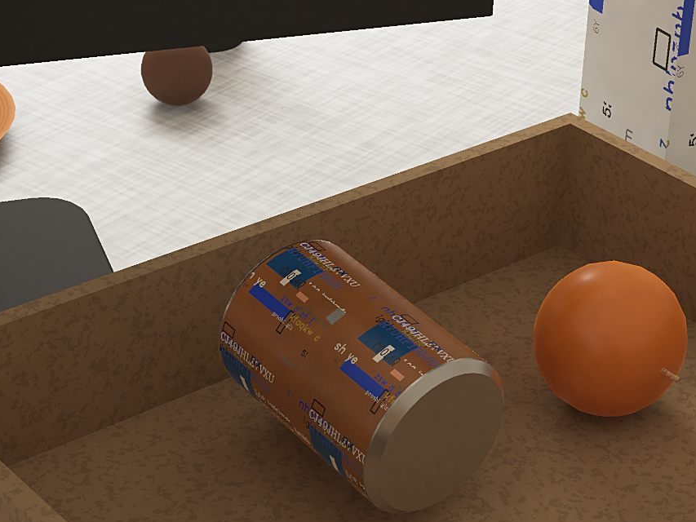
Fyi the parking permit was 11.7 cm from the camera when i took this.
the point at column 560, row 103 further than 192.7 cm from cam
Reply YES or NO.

NO.

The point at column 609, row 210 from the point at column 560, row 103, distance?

Close to 21.3 cm.

